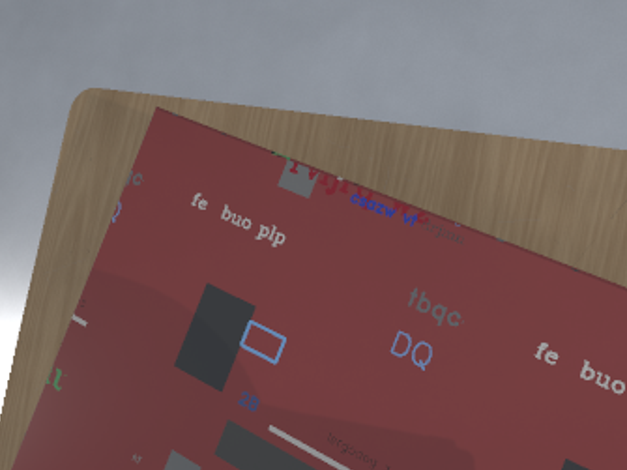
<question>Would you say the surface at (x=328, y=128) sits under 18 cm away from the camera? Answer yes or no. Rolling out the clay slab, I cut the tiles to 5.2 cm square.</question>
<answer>no</answer>
